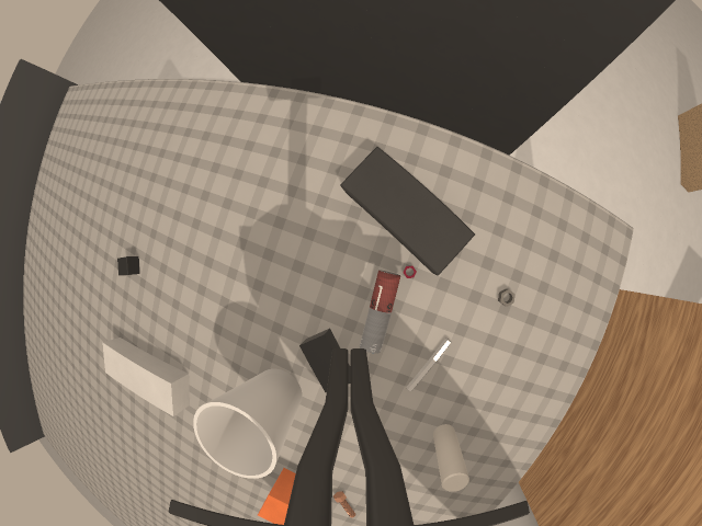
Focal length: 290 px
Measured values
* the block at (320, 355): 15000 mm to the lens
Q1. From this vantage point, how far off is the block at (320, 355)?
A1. Roughly 222 mm. The 15000 mm figure must have the wrong number or unit.

